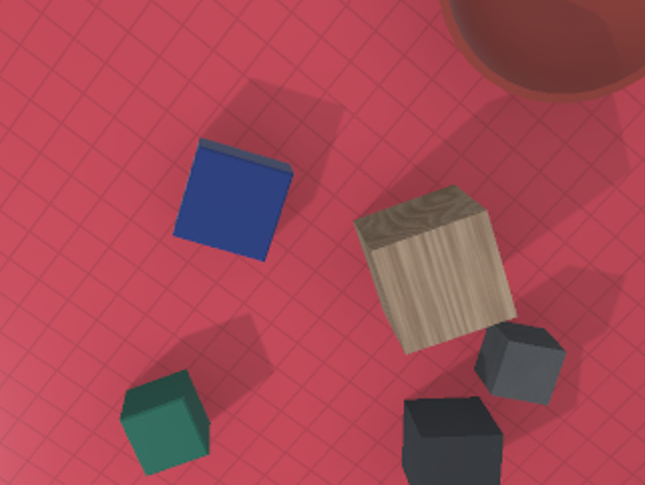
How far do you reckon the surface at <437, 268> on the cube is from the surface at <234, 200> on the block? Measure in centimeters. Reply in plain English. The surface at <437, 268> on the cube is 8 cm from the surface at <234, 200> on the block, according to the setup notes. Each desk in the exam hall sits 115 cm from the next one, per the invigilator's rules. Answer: It comes to 8 cm.
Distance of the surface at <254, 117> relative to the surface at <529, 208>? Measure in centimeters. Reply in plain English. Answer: I get 12 cm.
